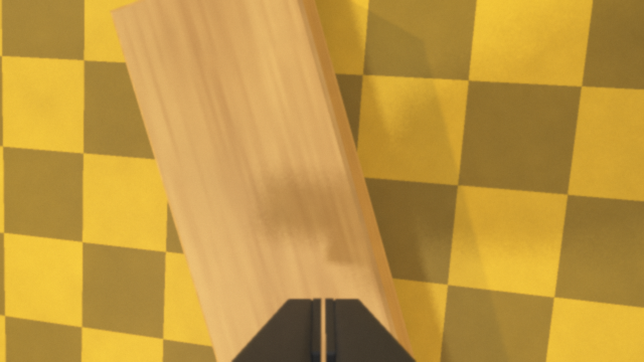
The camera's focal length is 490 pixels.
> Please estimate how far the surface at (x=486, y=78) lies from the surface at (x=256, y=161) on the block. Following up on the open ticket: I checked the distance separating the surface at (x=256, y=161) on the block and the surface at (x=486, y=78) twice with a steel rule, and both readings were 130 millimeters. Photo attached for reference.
130 millimeters
